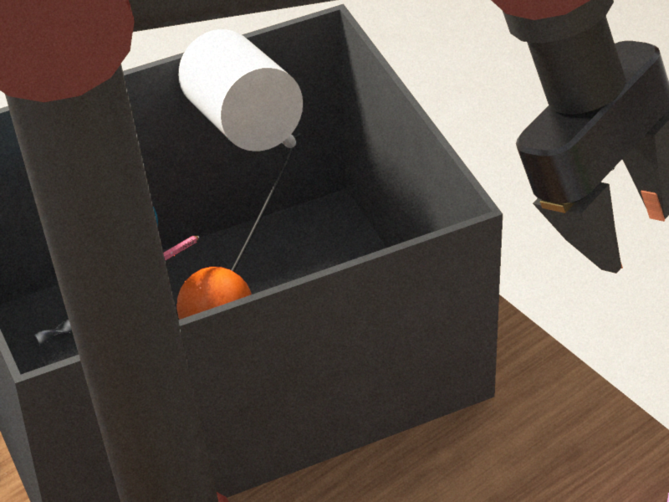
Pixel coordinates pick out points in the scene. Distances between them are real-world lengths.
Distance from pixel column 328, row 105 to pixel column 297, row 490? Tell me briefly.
0.38 meters or so.
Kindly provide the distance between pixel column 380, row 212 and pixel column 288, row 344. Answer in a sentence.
It comes to 0.31 meters.
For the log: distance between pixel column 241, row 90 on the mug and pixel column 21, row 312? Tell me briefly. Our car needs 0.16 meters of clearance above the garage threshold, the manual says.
About 0.33 meters apart.
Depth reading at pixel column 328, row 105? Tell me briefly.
1.73 meters.
